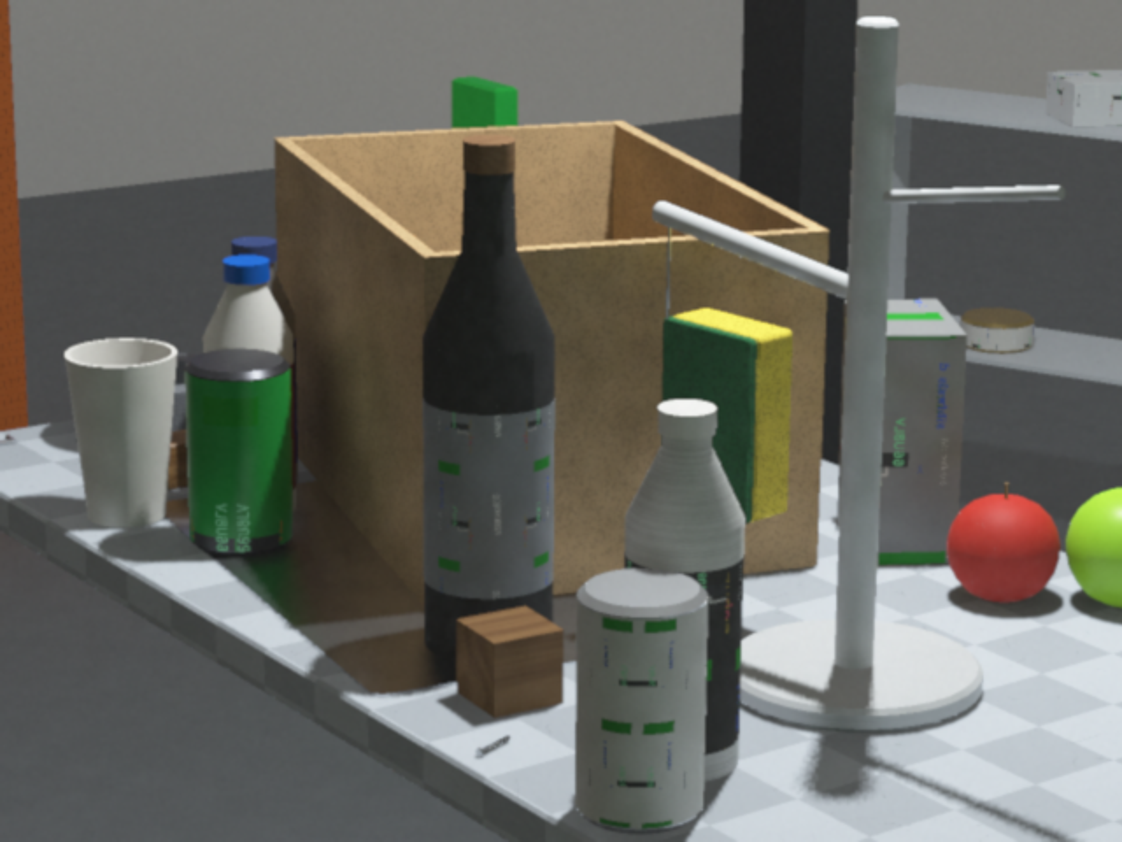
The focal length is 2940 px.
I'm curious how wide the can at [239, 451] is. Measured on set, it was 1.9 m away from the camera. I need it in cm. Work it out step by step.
Depth = 190.0 cm (as stated)
Opposite edges: (188, 453), (289, 451)
Span in pixels = √((289 − 188)² + (453 − 451)²) = 101 px
Physical span = depth × span in pixels / focal length = 190.0 × 101 / 2940 = 6.5 cm
